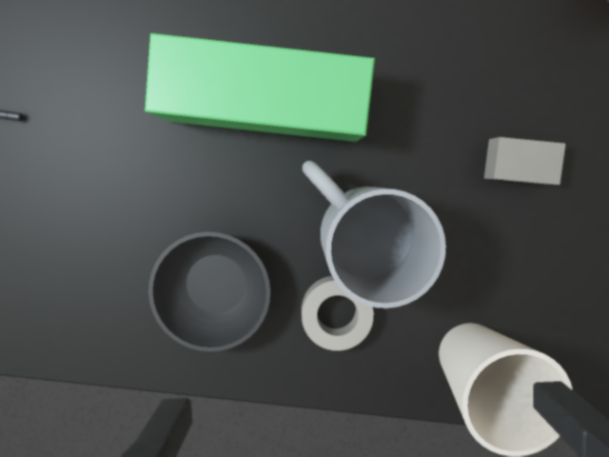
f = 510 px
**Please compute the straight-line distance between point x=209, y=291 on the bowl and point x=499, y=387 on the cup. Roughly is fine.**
~23 cm

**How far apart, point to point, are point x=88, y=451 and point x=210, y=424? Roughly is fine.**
~33 cm

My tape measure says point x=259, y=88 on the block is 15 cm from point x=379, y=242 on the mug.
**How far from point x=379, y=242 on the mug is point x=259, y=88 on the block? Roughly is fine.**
15 cm

